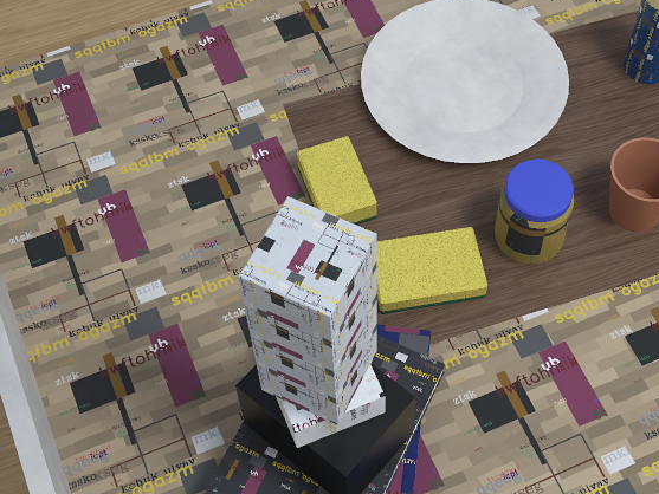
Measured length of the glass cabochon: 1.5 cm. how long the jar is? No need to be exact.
I'd put the jar at 11 cm.
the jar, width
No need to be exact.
About 7 cm across.
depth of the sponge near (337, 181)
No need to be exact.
127 cm or so.
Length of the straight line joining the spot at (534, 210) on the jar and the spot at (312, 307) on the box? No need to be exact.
I'd say 42 cm.
